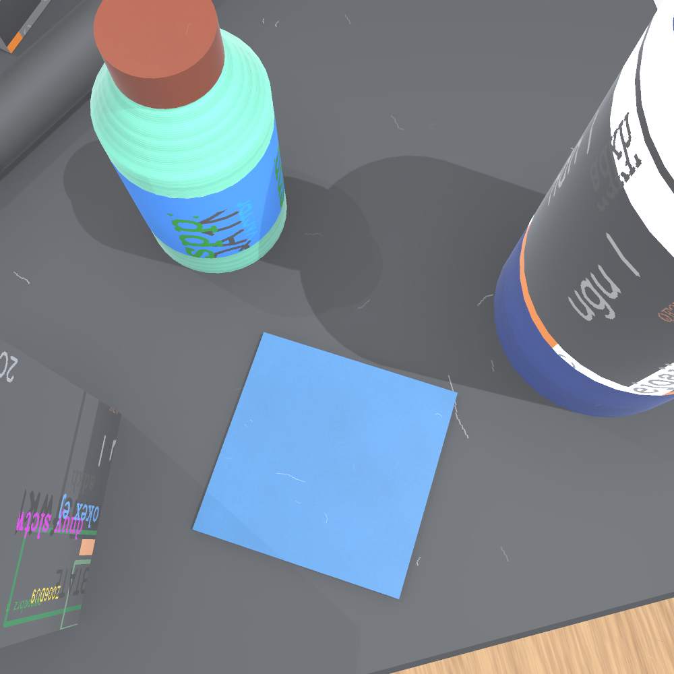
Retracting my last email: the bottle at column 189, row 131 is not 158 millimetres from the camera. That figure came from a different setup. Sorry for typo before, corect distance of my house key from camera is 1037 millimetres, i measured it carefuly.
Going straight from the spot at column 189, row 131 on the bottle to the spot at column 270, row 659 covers 164 millimetres.
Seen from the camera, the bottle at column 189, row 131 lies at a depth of 197 millimetres.
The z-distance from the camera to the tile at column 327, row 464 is 254 millimetres.
